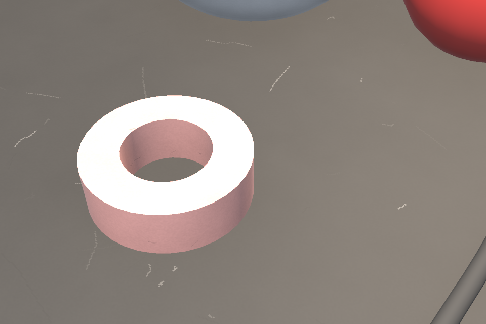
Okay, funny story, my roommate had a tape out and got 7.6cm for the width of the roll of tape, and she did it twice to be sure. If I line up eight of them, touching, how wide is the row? 60.8cm
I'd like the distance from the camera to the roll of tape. 25.2cm
